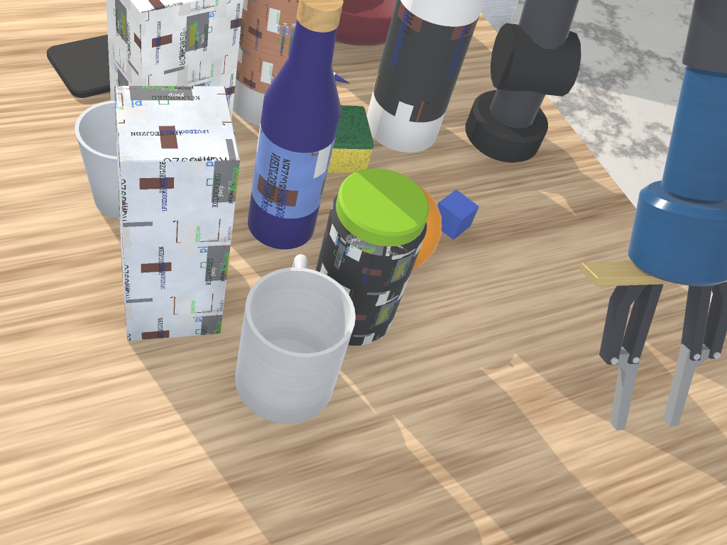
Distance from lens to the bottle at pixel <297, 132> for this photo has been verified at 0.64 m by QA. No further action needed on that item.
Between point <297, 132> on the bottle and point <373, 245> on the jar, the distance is 0.115 m.
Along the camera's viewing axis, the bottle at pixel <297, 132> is 0.64 m out.
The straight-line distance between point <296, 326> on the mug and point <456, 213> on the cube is 0.206 m.
